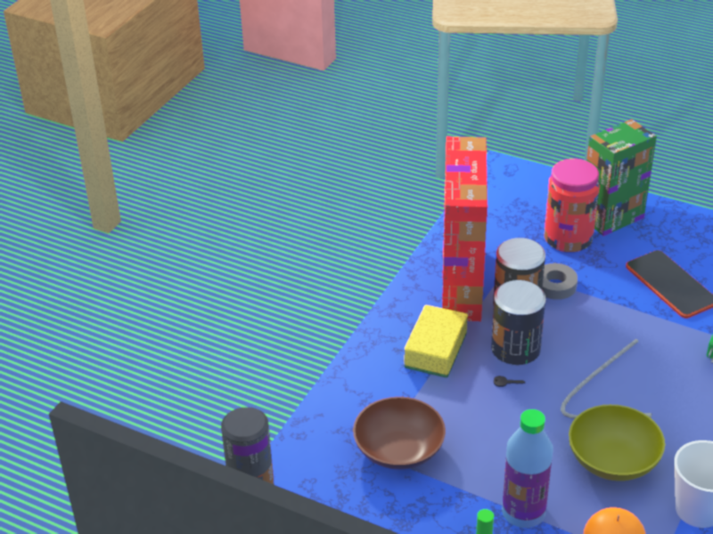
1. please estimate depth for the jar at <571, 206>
2.07 m
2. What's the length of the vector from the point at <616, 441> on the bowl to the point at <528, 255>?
0.32 m
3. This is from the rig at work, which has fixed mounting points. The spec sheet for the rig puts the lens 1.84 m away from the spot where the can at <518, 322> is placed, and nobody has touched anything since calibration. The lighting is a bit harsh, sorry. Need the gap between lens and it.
1.84 m
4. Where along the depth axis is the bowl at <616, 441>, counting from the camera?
1.78 m
